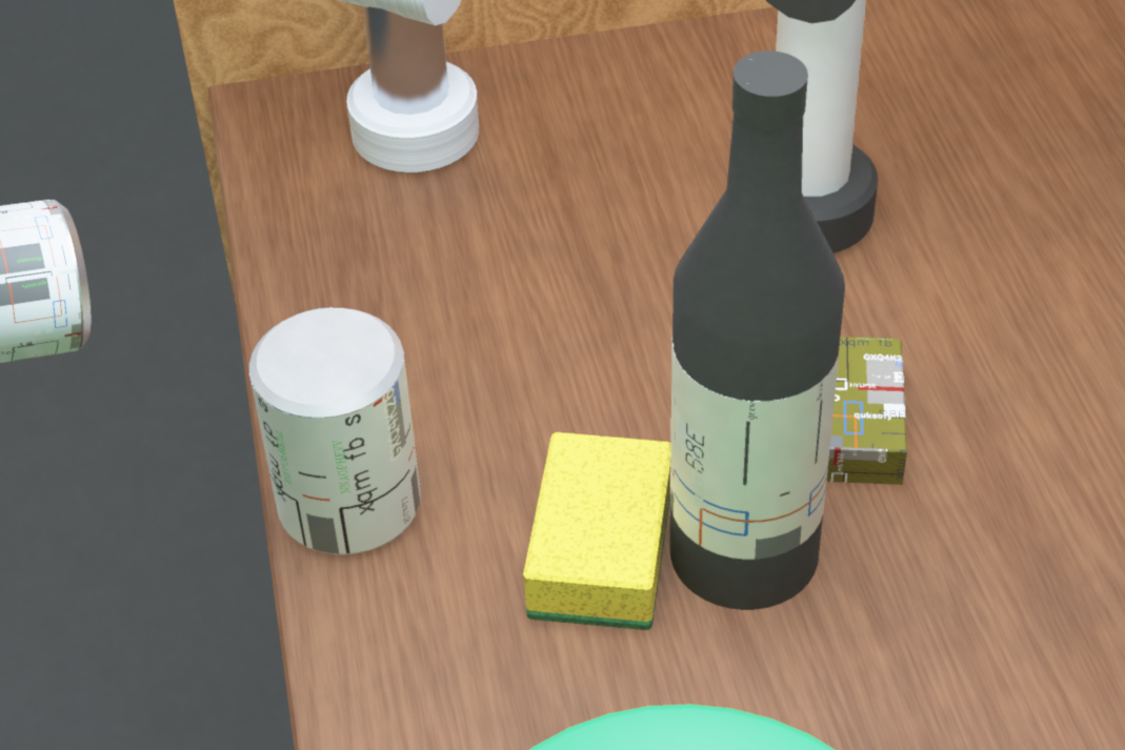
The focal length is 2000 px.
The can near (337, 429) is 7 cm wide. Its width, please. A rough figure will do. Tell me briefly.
It's 7 cm, as stated.

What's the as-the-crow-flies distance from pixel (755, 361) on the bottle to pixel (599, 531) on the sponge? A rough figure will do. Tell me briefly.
Straight line: 15 cm.

